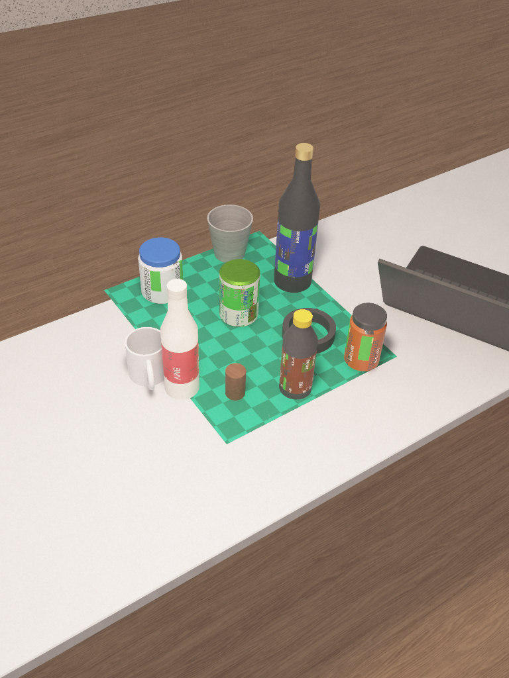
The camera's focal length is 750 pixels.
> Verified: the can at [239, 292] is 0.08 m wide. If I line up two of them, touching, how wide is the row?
0.16 m
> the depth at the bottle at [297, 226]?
around 1.55 m
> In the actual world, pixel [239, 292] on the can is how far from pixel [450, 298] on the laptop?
around 0.41 m
